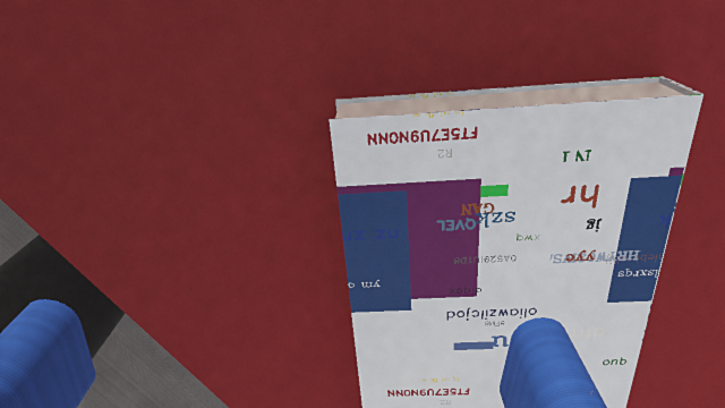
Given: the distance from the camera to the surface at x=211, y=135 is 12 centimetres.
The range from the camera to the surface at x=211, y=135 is 12 centimetres.
